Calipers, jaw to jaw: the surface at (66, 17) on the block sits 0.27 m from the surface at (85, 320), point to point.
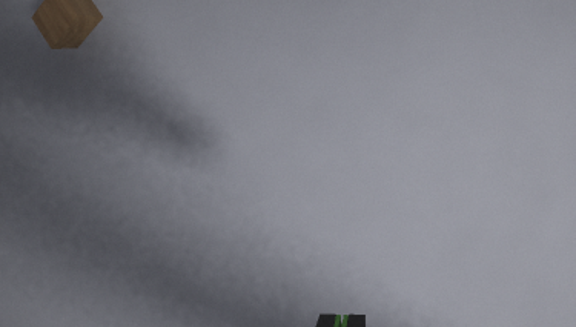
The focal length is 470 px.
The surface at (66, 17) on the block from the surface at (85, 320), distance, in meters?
0.27
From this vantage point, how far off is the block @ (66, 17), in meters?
0.309
